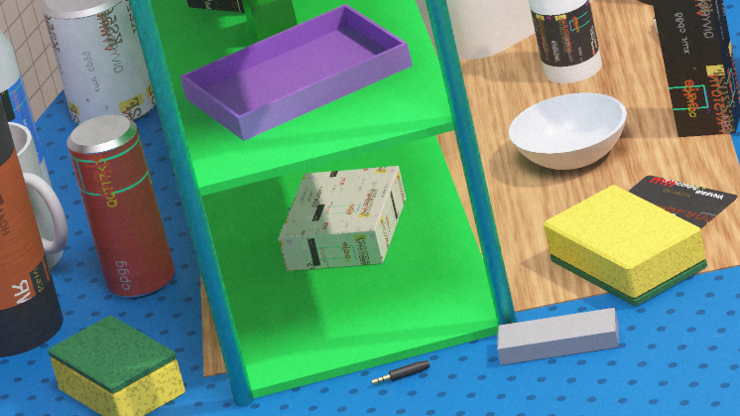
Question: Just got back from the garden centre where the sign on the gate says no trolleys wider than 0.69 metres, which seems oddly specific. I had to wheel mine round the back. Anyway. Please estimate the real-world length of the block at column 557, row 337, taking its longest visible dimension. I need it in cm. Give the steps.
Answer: Distance: about 273.2 cm
Edge pixels: (497, 345), (617, 327)
Span in the image = sqrt((617 - 497)^2 + (345 - 327)^2) = 121 px
Focal length: about 3890 px
Physical span = distance * span in the image / focal length = 273.2 * 121 / 3890 = 8.5 cm
